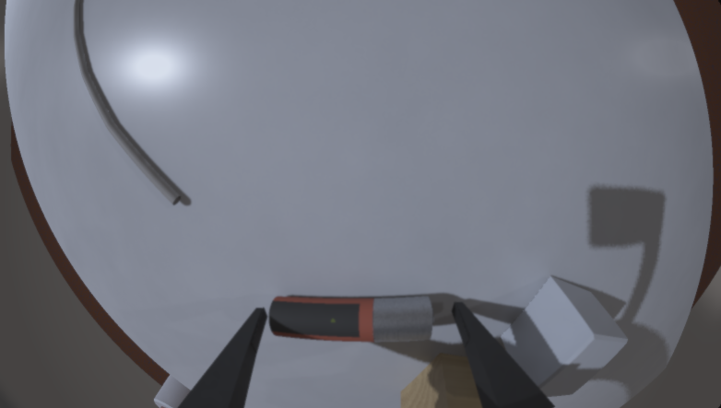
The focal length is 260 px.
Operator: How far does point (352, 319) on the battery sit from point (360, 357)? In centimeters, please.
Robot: around 5 centimetres
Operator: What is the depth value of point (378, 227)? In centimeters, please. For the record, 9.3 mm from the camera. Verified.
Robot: That 9.3 mm doesn't fit this picture. I'd estimate 9.3 centimetres.
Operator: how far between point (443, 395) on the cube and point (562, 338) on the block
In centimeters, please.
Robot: around 5.9 centimetres
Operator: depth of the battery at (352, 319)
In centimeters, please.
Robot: around 9 centimetres
